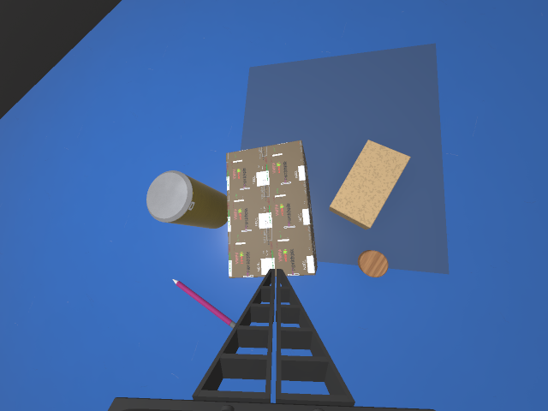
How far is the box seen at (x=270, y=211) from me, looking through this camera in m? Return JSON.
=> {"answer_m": 0.257}
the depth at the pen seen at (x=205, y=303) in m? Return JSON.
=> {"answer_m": 0.339}
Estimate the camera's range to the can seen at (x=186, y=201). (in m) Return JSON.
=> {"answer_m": 0.249}
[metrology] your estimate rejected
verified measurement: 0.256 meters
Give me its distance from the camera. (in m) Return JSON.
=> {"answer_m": 0.256}
